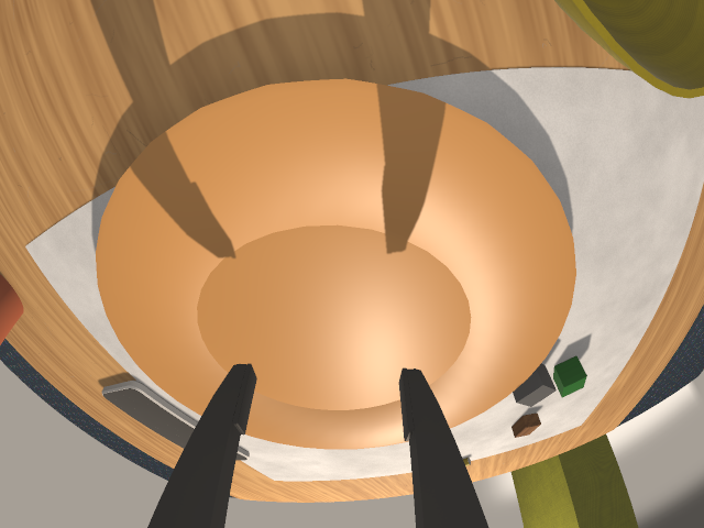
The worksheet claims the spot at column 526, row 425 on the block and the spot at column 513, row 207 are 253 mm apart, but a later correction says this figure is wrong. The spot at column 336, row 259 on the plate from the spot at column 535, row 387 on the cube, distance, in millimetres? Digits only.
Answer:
157
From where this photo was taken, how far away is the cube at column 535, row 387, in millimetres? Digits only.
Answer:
170
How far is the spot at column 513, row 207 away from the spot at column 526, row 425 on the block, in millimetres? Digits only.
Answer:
239
